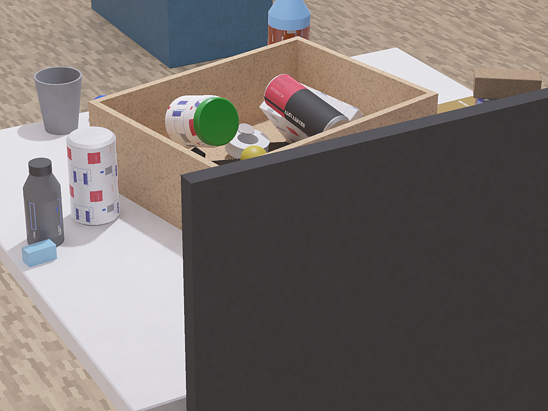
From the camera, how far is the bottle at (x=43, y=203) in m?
1.8 m

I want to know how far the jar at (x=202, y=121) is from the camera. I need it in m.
1.91 m

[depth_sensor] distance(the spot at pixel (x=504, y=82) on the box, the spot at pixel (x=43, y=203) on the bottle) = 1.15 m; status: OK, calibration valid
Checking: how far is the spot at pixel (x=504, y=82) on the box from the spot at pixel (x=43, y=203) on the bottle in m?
1.15 m

